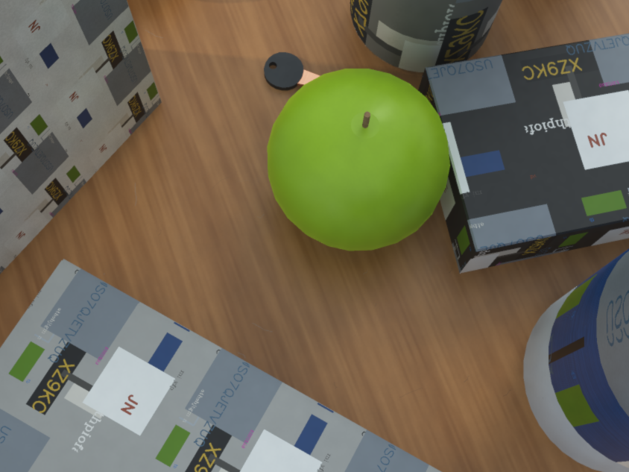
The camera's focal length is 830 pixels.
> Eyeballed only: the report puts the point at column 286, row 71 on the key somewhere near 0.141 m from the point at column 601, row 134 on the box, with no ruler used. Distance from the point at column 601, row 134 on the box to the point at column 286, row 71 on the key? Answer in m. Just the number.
0.156
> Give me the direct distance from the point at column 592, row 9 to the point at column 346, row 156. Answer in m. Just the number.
0.195
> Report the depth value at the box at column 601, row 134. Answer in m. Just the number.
0.371
